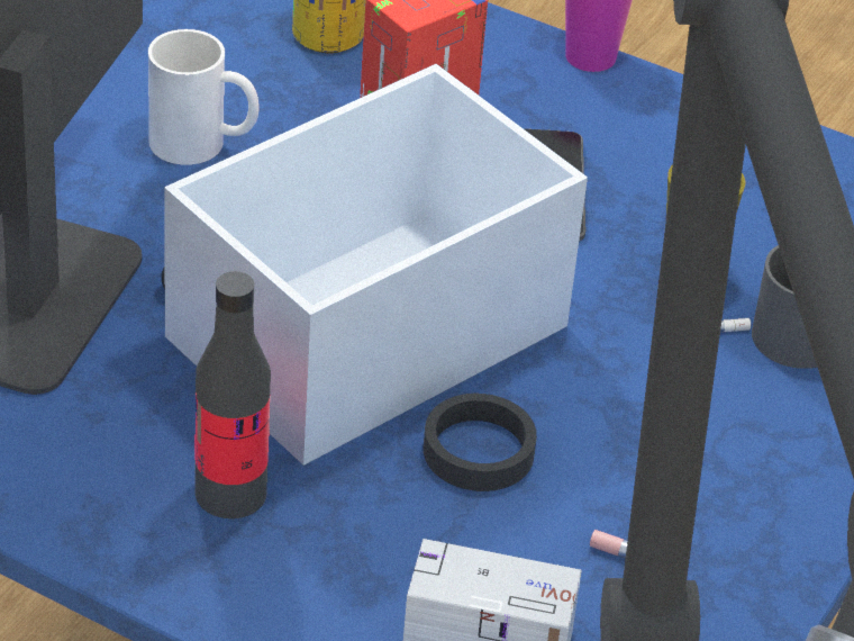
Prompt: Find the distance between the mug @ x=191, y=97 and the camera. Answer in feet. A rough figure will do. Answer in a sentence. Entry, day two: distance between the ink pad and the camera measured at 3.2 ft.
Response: Seen from the camera, the mug @ x=191, y=97 lies at a depth of 8 ft.

